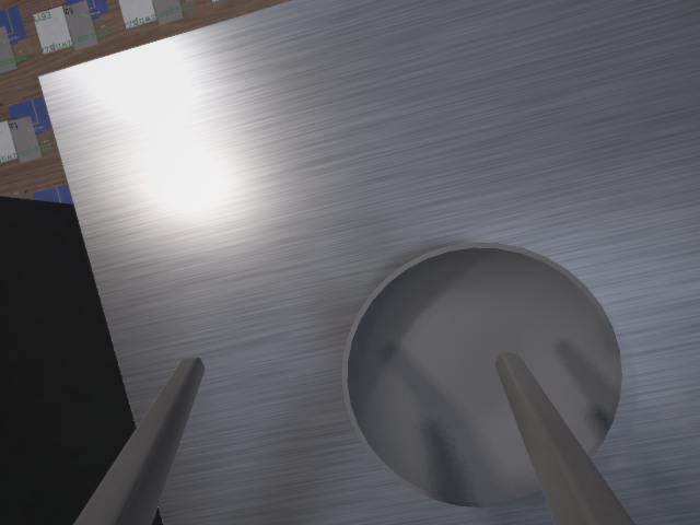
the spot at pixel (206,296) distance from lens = 0.223 metres
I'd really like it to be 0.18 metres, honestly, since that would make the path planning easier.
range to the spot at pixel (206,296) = 0.223 metres
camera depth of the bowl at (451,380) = 0.211 metres
